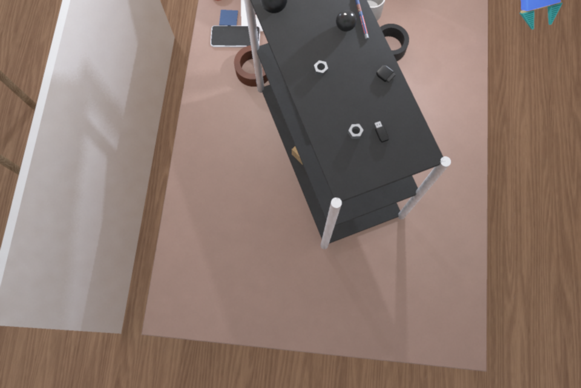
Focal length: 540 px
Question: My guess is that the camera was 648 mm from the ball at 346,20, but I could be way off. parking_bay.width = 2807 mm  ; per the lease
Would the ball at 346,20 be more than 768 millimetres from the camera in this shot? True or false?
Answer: true

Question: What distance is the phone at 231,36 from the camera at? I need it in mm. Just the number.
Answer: 1655

